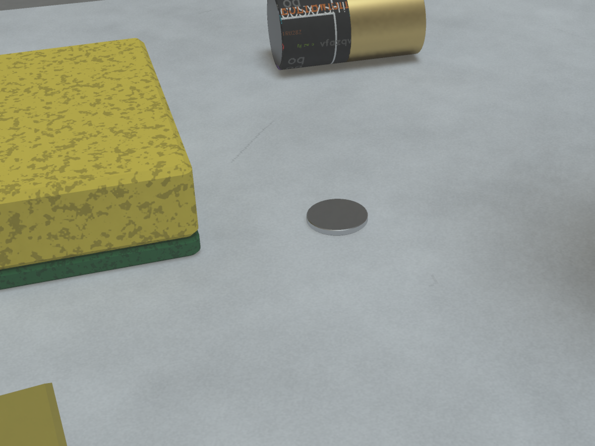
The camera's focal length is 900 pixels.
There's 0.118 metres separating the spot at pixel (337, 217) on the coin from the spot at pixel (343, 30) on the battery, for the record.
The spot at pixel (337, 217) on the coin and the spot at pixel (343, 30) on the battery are 0.118 metres apart.
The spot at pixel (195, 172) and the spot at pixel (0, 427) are 0.146 metres apart.
